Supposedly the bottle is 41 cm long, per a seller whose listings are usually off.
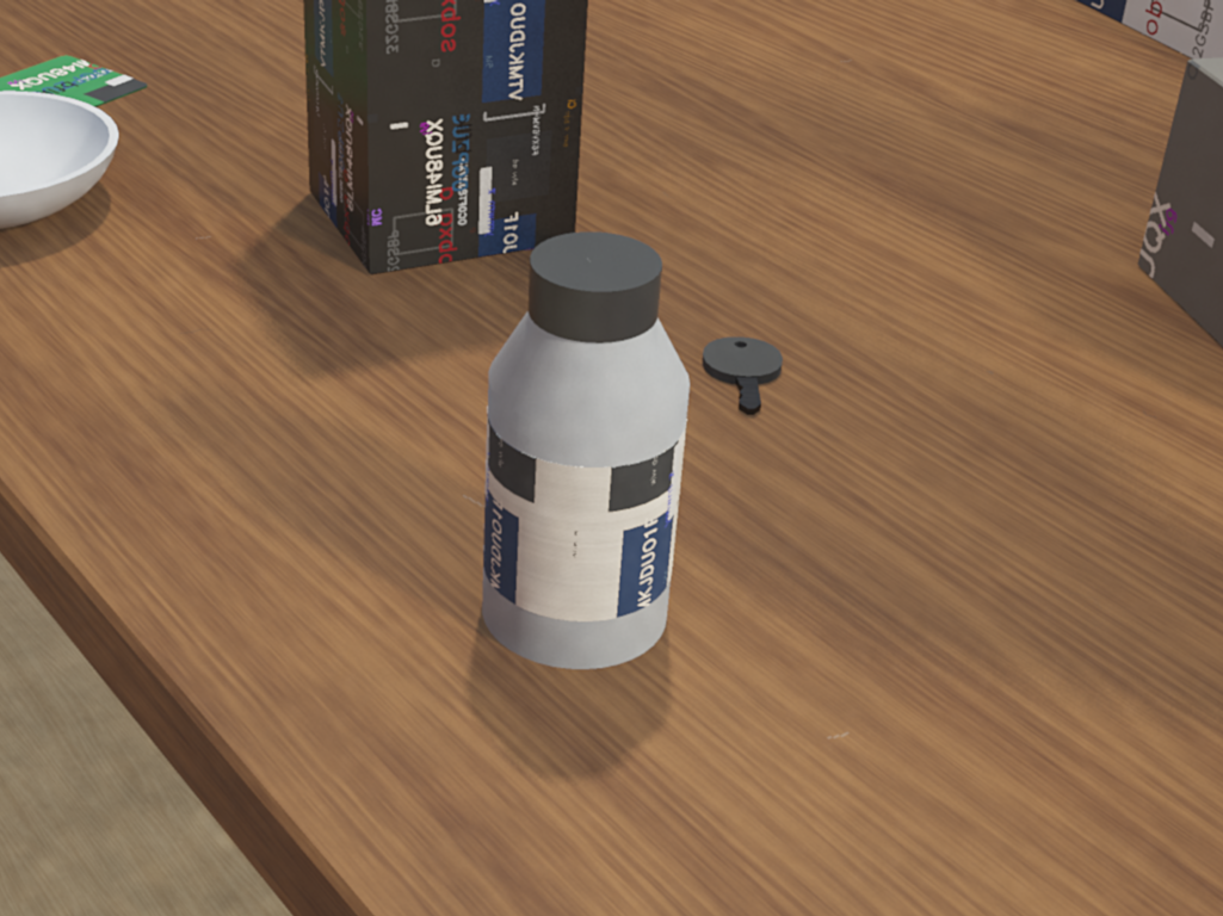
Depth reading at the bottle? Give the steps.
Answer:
True size ~ 10.7 cm
Opposite edges: (563, 666), (602, 233)
Size in the image = sqrt((602 - 563)**2 + (666 - 233)**2) = 435 px
Focal length ~ 1820 px
Depth = focal length * true size / size in the image = 1820 * 10.7 / 435 = 44.8 cm
